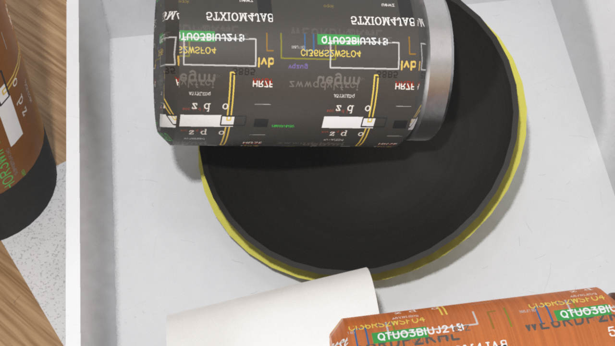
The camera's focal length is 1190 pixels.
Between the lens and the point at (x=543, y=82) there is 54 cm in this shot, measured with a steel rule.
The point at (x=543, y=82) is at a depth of 54 cm.
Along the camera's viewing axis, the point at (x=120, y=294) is 47.8 cm out.
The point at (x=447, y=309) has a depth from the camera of 36.4 cm.
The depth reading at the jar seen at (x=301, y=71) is 42.4 cm.
